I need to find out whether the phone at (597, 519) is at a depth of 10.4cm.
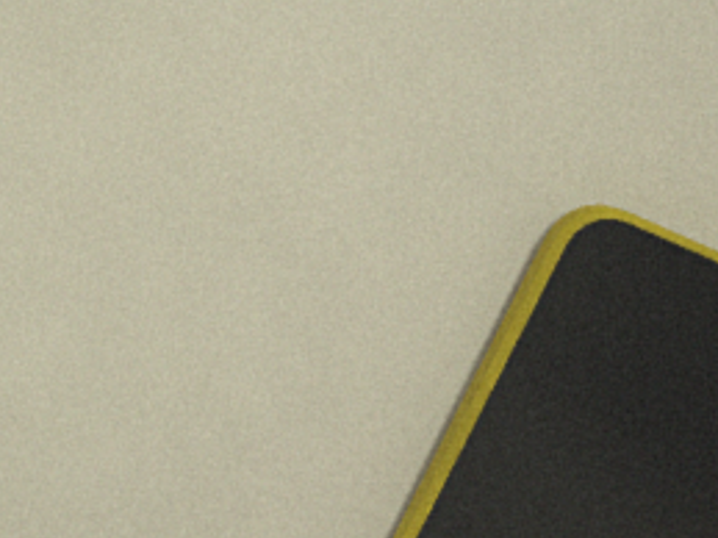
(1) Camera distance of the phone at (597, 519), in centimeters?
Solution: 22.4
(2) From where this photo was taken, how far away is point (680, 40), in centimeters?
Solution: 21.5
